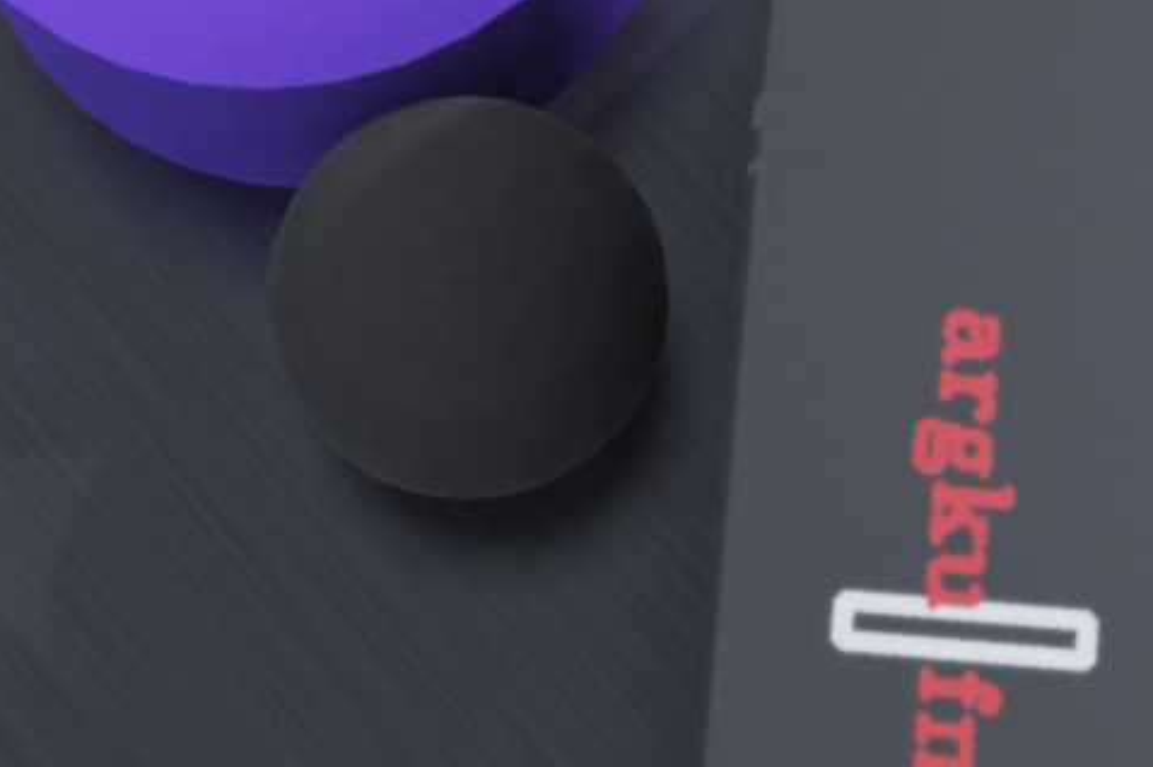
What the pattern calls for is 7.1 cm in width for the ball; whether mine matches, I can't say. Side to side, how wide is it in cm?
5.5
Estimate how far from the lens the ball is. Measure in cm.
39.8
